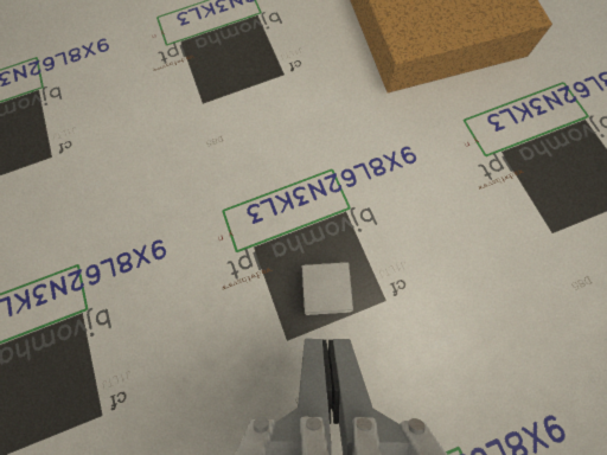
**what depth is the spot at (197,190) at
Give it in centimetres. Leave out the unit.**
26

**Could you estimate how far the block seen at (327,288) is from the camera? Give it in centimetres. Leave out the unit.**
20.7

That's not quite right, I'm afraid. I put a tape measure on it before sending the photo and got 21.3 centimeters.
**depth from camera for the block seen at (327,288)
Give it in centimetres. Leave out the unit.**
21.3

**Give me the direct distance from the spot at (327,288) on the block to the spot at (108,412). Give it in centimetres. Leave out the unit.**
16.4

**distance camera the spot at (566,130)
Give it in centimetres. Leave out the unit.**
26.8

